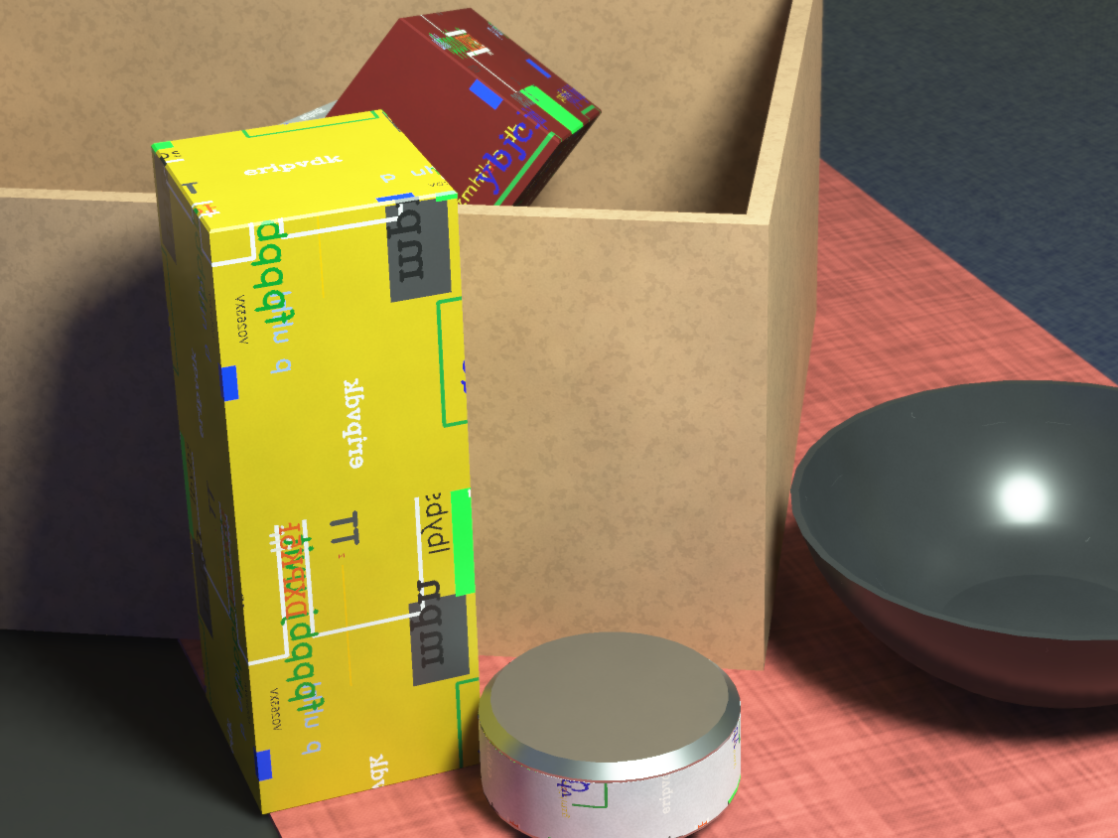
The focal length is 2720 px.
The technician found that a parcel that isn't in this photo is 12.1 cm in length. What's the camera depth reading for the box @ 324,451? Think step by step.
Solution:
True span ≈ 21.8 cm
Edge pixels: (299, 122), (365, 789)
Span in pixels = √((365 − 299)² + (789 − 122)²) = 670 px
Distance from the camera = focal length × true span / span in pixels = 2720 × 21.8 / 670 = 88.5 cm
